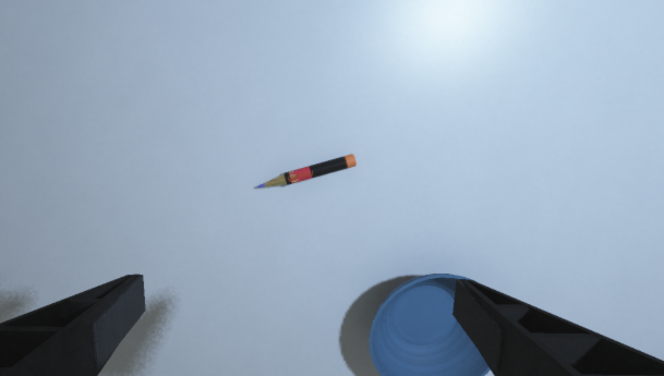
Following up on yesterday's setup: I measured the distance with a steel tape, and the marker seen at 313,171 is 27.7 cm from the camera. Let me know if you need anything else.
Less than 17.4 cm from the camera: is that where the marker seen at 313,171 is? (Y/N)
N.

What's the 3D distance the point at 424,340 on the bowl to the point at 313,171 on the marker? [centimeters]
Straight line: 18.4 cm.

